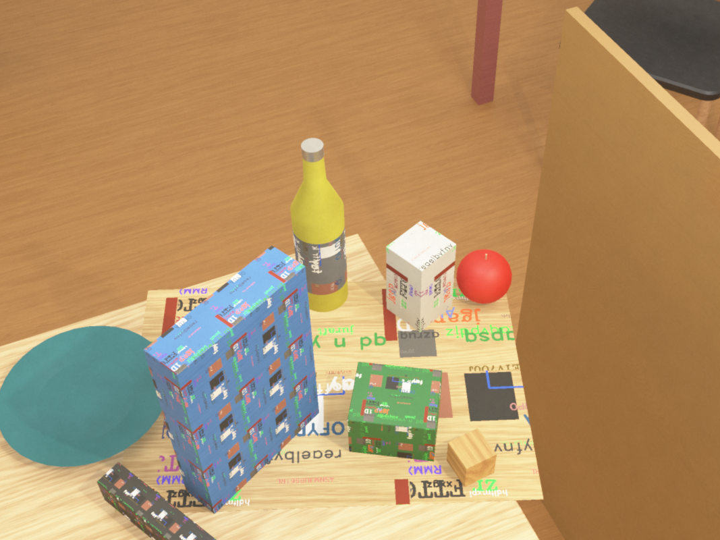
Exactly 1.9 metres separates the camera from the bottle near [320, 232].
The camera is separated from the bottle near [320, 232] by 1.9 metres.
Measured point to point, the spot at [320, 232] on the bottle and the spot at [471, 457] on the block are 0.51 metres apart.
